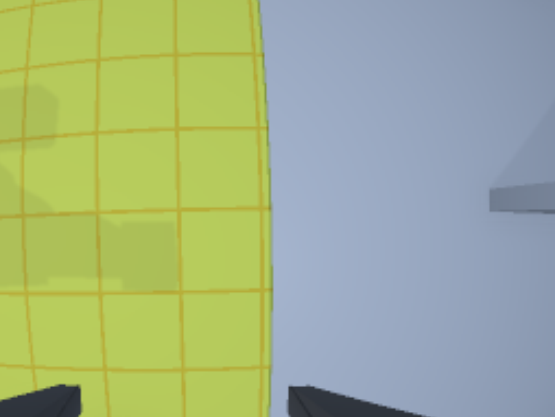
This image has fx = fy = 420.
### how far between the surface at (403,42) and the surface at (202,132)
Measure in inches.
about 36.8 inches

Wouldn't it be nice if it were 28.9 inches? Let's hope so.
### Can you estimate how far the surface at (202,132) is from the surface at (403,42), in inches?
about 36.8 inches

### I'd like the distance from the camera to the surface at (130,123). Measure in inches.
about 10 inches

